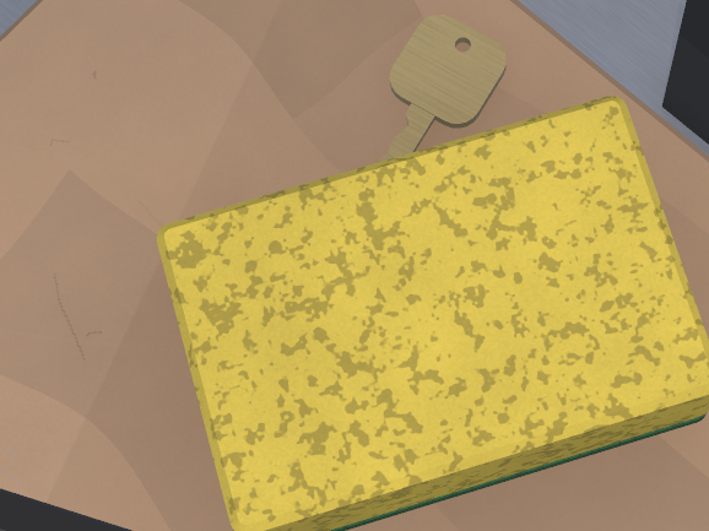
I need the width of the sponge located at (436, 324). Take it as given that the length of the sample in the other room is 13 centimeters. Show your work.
Distance from the camera ≈ 51.6 cm
Edges: (386, 160), (486, 485)
Apparent span = √((486 − 386)² + (485 − 160)²) = 340 px
Focal length ≈ 2220 px
Actual span = distance from the camera × apparent span / focal length = 51.6 × 340 / 2220 = 7.9 cm
